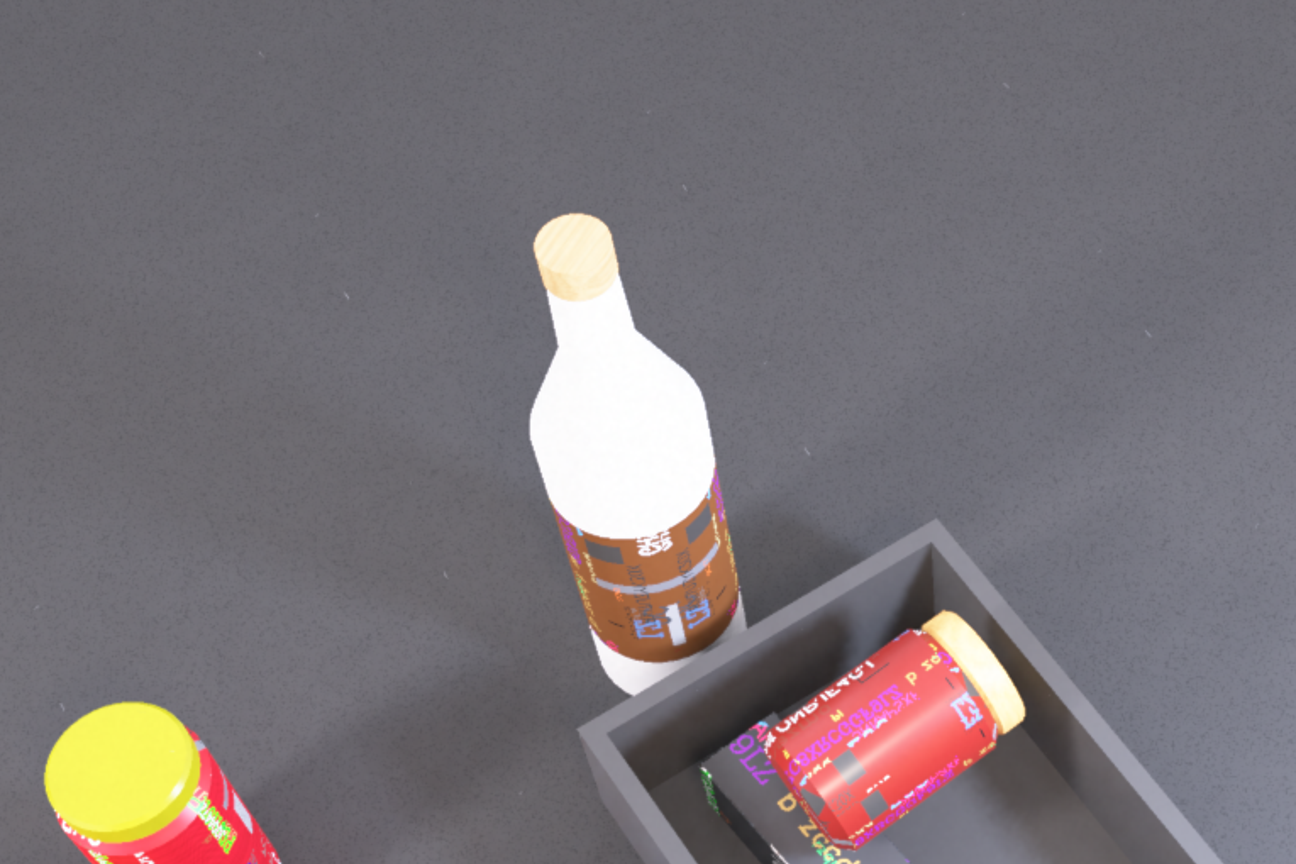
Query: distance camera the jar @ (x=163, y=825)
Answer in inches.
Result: 37
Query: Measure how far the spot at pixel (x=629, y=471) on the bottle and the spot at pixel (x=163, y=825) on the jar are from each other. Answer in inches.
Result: 9.8
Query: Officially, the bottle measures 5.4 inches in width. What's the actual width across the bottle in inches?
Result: 5.4
